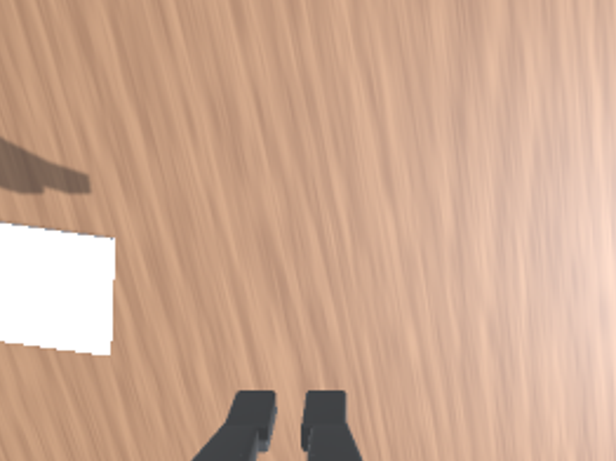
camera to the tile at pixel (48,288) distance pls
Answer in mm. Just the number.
267
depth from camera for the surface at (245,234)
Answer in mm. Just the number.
258
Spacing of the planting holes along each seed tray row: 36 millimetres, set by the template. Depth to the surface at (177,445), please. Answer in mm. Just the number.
282
